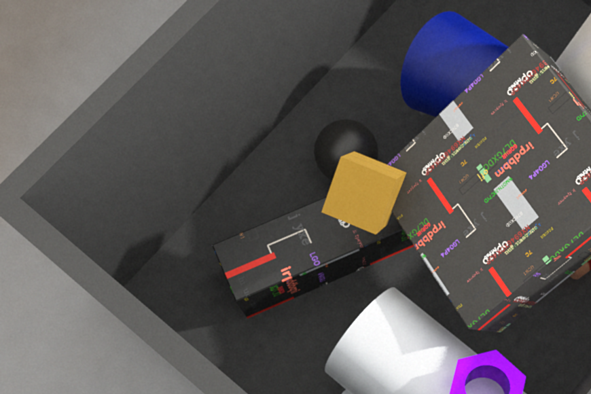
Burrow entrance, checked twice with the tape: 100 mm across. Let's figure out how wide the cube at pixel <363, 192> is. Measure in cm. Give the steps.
Depth: about 50.4 cm
Endpoints: (333, 180), (393, 204)
Apparent span = sqrt((393 - 333)^2 + (204 - 180)^2) = 65 px
Focal length: about 910 px
Actual span = depth * apparent span / focal length = 50.4 * 65 / 910 = 3.6 cm
